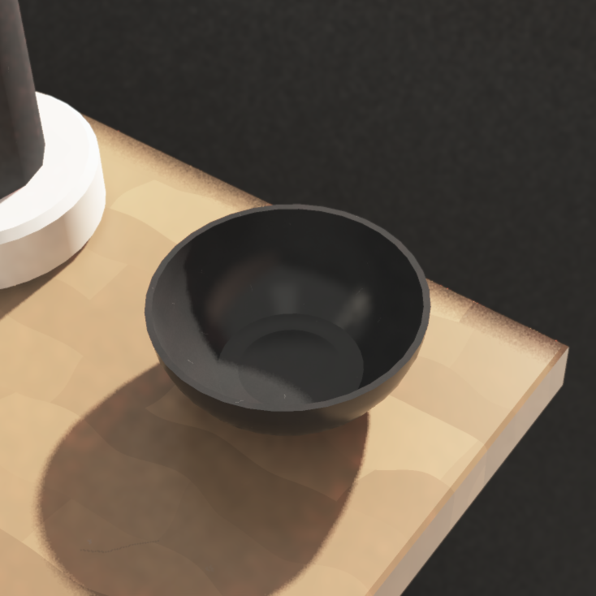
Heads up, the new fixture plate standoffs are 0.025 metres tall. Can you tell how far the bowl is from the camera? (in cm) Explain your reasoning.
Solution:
Actual size ≈ 11.5 cm
Opposite edges: (145, 320), (428, 320)
Size in the image = 428 - 145 = 283 px
Focal length ≈ 1440 px
Depth = focal length * actual size / size in the image = 1440 * 11.5 / 283 = 58.5 cm
